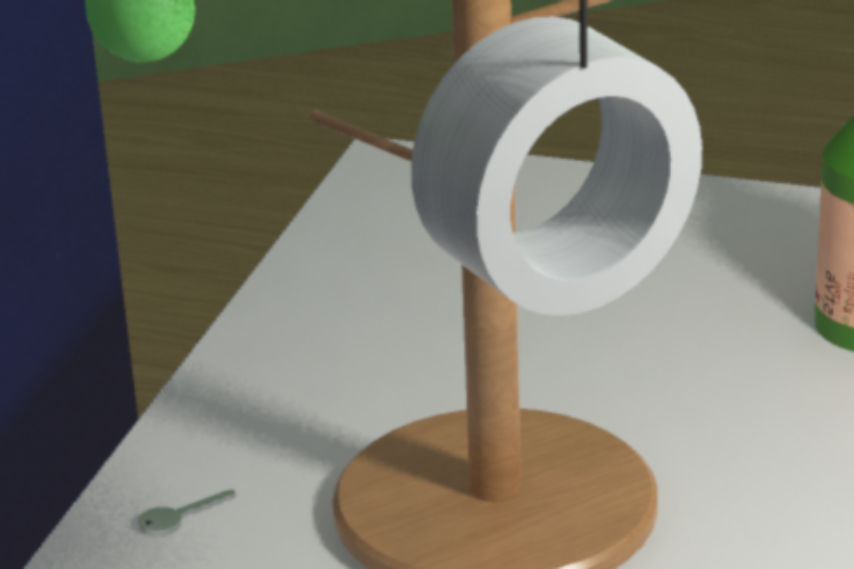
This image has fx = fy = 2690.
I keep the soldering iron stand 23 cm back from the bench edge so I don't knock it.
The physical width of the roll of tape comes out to 11.4 cm.
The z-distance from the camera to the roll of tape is 100.6 cm.
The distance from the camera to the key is 130.4 cm.
